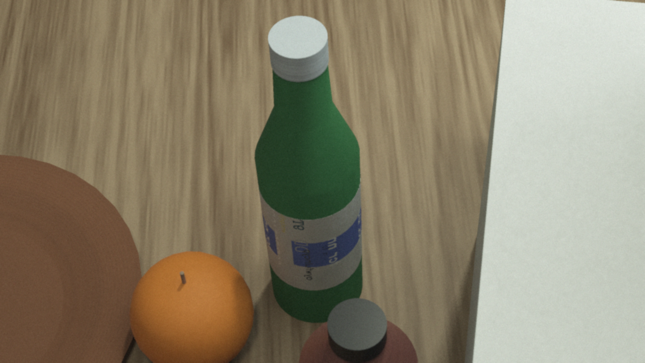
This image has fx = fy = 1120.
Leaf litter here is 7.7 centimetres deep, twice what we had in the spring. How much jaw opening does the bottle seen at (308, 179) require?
5.8 centimetres

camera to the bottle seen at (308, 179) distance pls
61 centimetres

